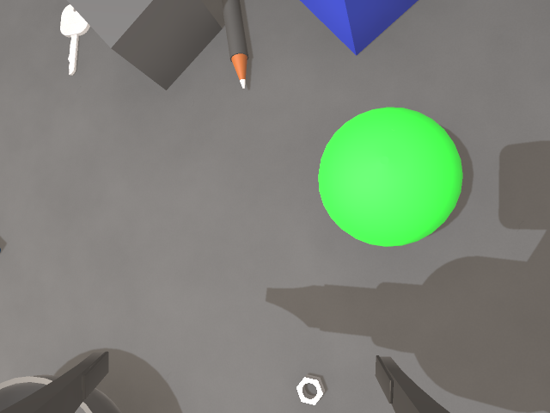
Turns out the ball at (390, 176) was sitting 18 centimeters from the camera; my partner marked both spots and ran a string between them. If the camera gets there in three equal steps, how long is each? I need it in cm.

6 cm.

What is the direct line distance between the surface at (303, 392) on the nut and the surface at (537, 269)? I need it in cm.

14.9 cm.

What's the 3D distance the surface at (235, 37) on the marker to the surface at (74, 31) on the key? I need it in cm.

15.7 cm.

